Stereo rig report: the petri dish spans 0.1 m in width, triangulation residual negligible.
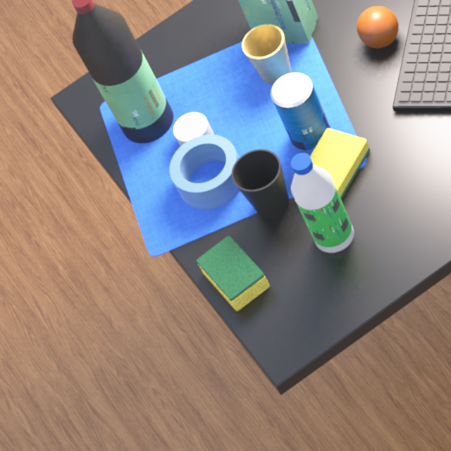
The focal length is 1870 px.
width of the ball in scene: 0.06 m.
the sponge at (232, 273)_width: 0.07 m.
